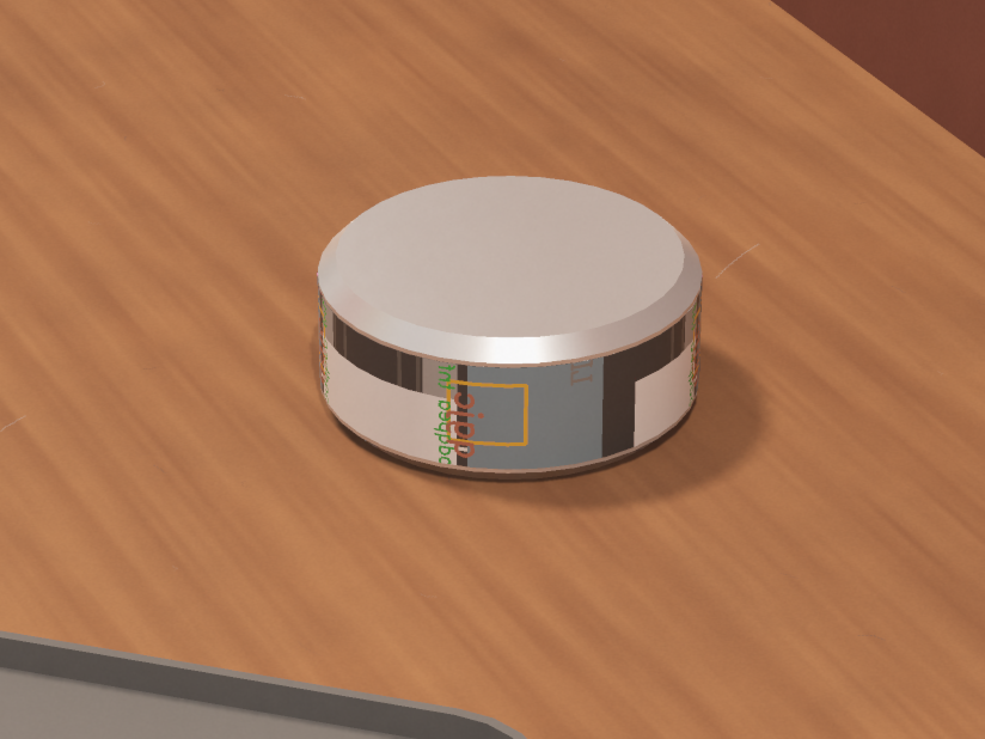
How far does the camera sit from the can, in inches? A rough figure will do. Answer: Roughly 34 in.
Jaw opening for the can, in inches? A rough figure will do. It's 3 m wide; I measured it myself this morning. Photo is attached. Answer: 3 m can't be right. It looks like about 3 in.
